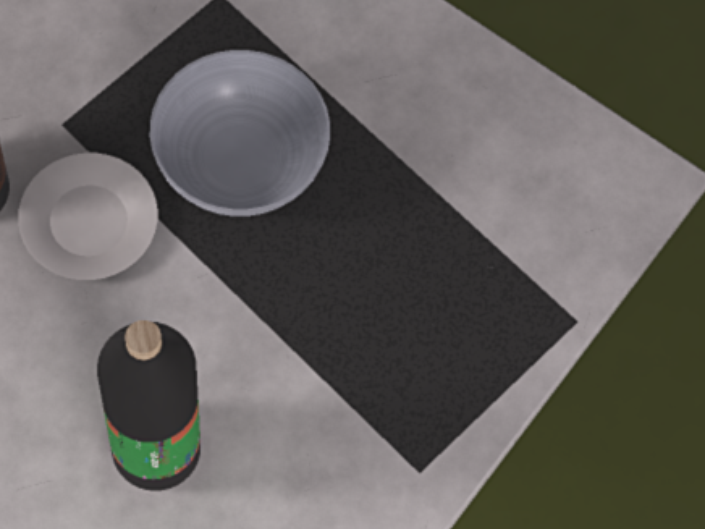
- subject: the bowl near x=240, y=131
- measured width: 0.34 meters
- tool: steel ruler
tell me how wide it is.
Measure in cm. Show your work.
Real span ≈ 34.0 cm, as given
There's nothing to calculate: the width is 34.0 cm.
